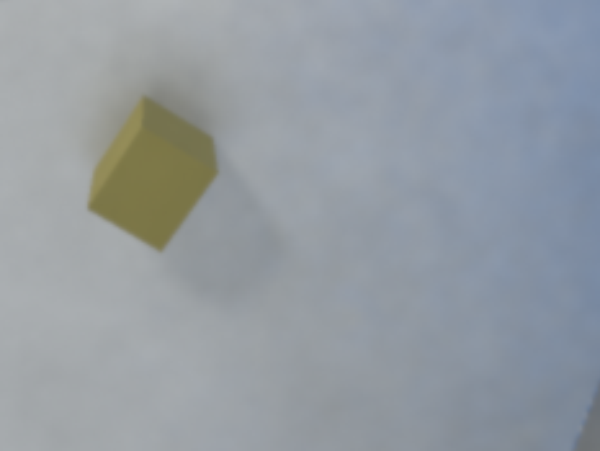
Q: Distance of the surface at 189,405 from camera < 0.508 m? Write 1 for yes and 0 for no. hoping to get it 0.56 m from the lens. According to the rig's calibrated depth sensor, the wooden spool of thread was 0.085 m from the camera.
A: 1
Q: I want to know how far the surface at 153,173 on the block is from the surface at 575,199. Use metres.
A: 0.154 m
